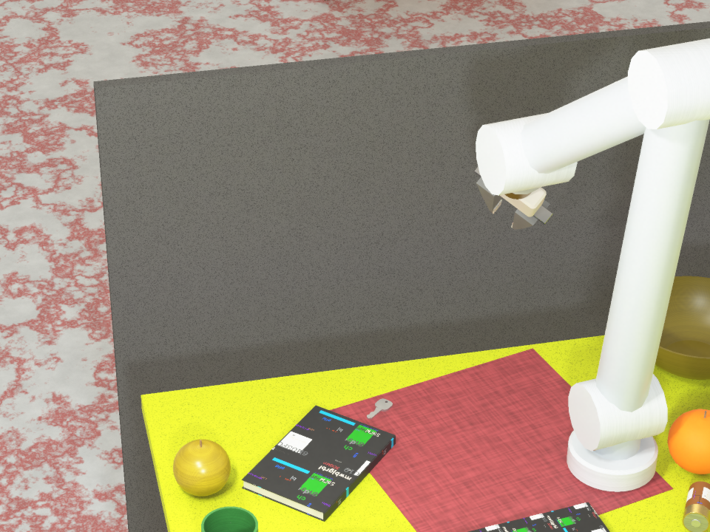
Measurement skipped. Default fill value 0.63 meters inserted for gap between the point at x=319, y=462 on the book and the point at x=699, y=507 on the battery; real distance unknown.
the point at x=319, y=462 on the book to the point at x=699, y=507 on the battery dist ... 0.47 meters
